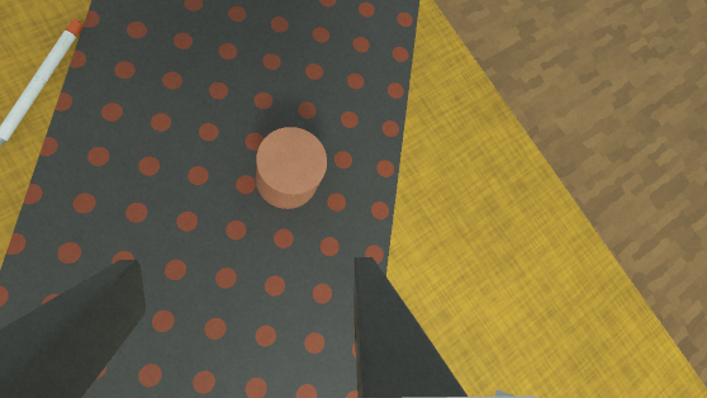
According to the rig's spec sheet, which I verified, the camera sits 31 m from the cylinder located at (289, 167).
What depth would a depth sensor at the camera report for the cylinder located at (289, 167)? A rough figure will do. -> Roughly 31 centimetres. The 31 m figure must have the wrong number or unit.
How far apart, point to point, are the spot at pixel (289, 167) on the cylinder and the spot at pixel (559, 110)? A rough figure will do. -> 116 centimetres
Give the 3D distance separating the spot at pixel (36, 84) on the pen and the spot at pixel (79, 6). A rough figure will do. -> 7 centimetres
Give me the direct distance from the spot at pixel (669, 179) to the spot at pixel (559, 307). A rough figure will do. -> 118 centimetres
